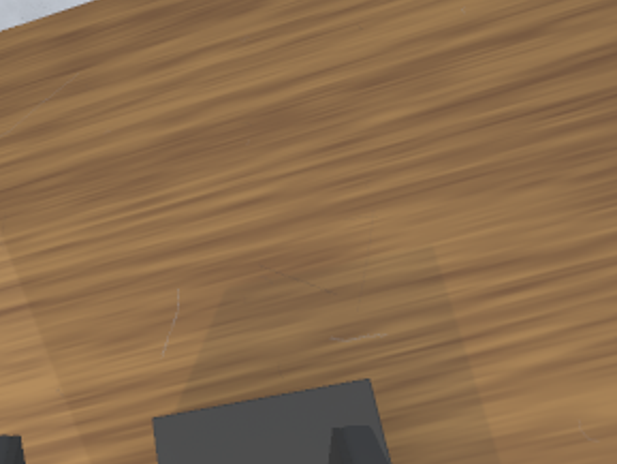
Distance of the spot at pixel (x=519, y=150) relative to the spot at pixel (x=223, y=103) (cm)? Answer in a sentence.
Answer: The 3D distance between the spot at pixel (x=223, y=103) and the spot at pixel (x=519, y=150) comes to 13.9 cm.
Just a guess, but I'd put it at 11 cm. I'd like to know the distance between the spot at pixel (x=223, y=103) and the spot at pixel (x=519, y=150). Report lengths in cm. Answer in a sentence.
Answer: Between the spot at pixel (x=223, y=103) and the spot at pixel (x=519, y=150), the distance is 13.9 cm.
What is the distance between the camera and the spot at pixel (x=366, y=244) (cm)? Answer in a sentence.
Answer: The distance from the camera to the spot at pixel (x=366, y=244) is 32 cm.
